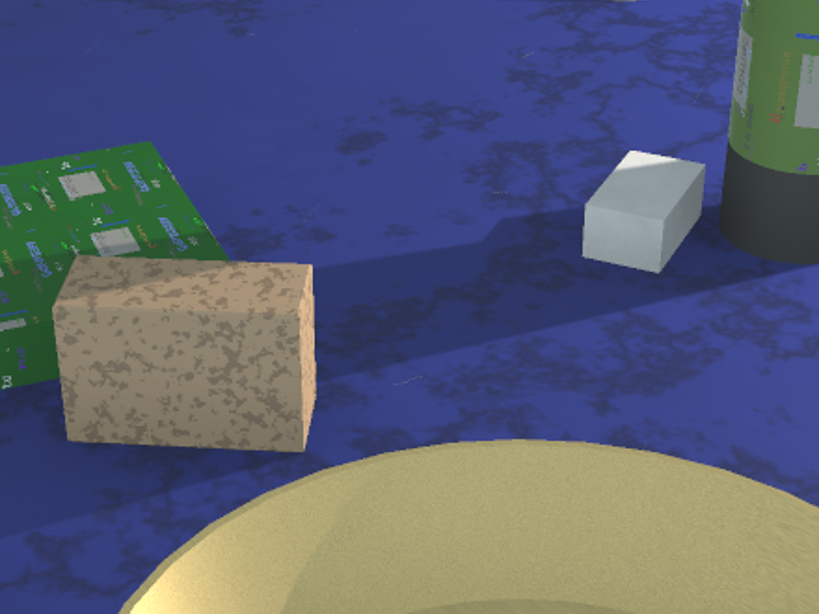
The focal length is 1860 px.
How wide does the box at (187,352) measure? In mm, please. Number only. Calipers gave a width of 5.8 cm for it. 58
